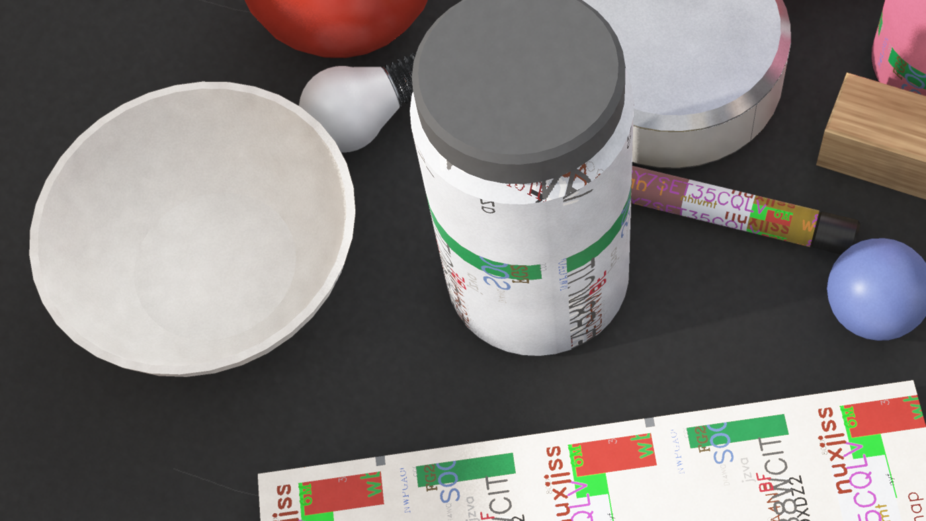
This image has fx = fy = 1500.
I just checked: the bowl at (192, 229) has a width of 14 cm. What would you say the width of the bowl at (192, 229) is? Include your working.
True size ≈ 14.0 cm (from the question)
Answer: 14.0 cm
